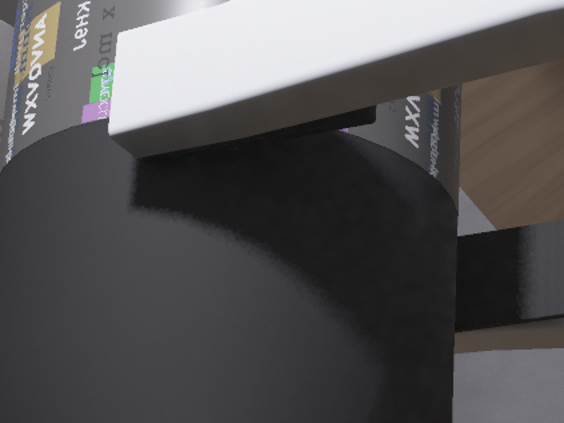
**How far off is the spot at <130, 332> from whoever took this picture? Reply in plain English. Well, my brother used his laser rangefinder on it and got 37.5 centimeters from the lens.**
37.5 centimeters from the camera.

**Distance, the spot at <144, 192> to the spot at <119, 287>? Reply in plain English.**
I get 1.7 centimeters.

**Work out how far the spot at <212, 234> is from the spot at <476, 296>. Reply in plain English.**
8.2 centimeters

